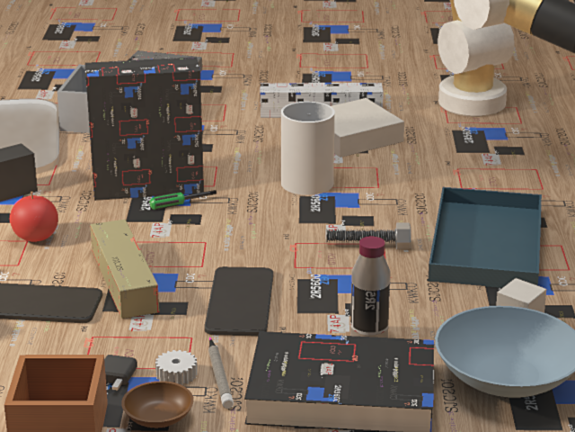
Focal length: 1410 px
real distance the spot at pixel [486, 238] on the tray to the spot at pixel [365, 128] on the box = 1ft
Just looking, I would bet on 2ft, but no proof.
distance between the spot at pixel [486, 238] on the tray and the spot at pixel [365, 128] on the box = 1ft
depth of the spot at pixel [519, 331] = 5ft
